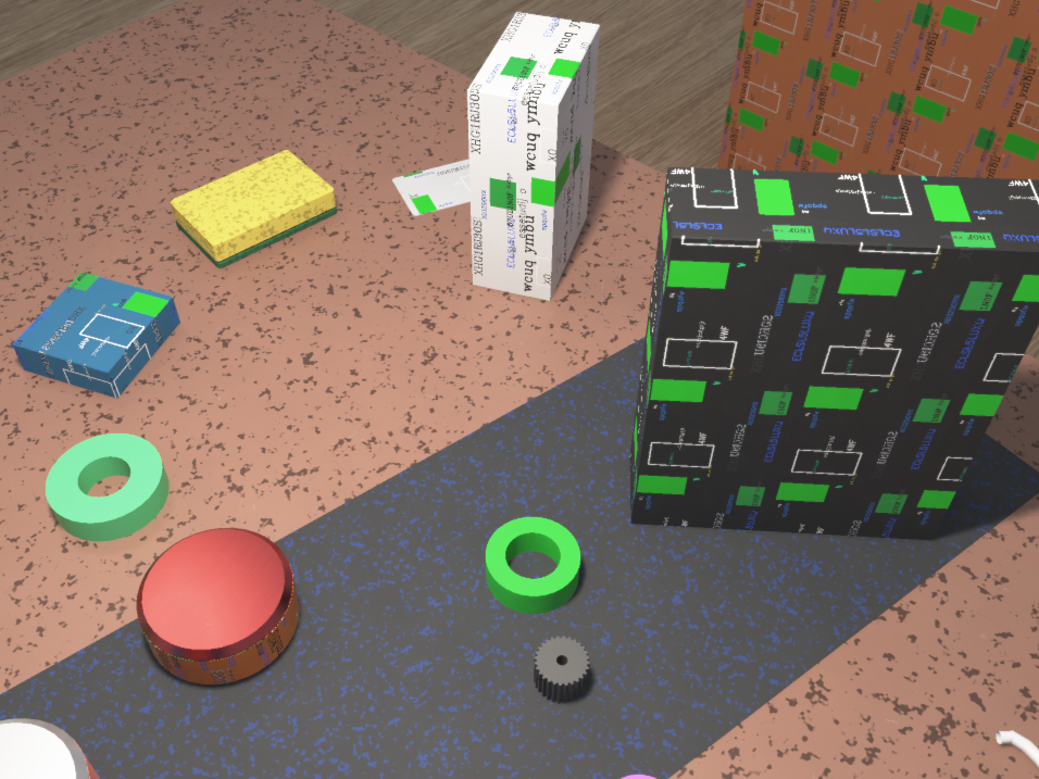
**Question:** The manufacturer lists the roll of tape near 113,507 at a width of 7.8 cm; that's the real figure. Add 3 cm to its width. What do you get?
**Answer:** 10.8 cm.

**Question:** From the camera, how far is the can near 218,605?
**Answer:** 66.6 cm.

